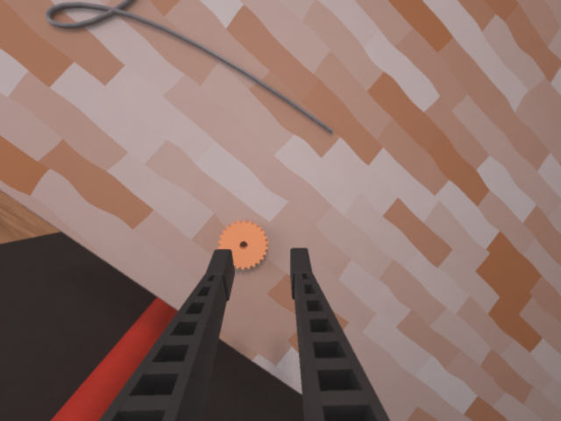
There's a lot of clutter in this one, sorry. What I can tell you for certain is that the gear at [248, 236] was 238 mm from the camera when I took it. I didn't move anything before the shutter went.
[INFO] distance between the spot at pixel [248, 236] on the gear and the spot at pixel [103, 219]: 146 mm.
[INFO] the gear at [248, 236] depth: 238 mm.
